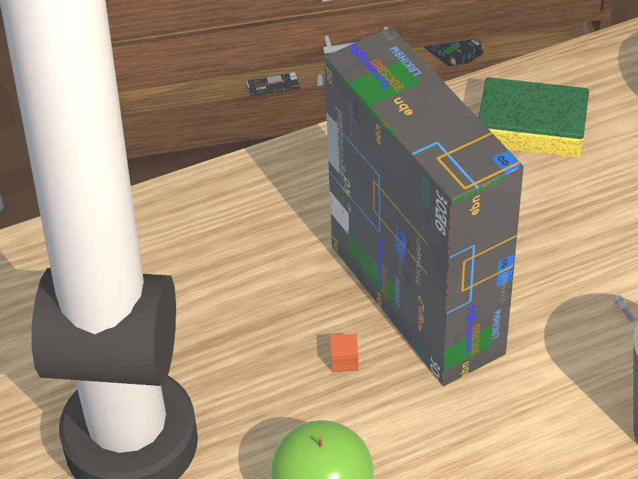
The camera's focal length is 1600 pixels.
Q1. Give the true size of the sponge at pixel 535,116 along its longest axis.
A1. 9 cm

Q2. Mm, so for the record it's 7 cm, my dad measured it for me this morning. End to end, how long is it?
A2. 7 cm

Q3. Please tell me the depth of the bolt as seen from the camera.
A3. 98 cm

